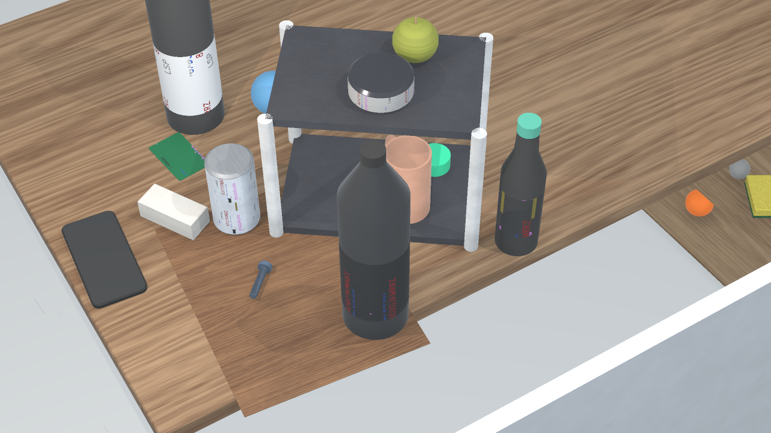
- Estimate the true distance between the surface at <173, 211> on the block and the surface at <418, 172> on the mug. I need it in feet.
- 1.1 feet
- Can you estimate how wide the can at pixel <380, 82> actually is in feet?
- 0.3 feet
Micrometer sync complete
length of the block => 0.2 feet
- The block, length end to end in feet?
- 0.2 feet
